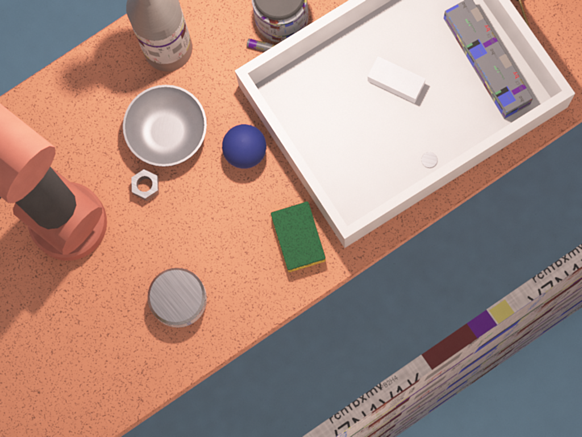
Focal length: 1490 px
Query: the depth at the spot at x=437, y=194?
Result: 2.23 m.
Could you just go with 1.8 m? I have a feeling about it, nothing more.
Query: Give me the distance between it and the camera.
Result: 2.23 m.
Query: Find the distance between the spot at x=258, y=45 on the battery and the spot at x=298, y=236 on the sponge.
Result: 0.31 m.
